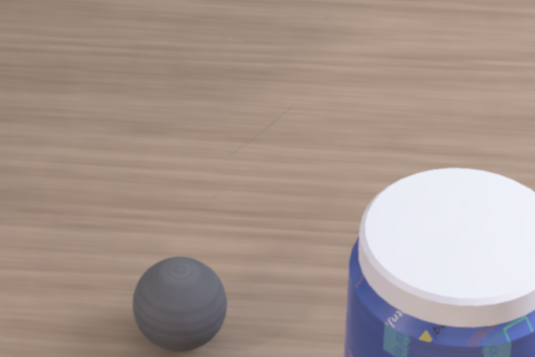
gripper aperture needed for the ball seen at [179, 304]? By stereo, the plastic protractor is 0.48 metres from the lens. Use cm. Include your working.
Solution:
Depth ≈ 137.0 cm
Edge pixels: (132, 304), (226, 304)
Span in the image = 226 − 132 = 94 px
Focal length ≈ 3280 px
True span = depth × span in the image / focal length = 137.0 × 94 / 3280 = 3.9 cm
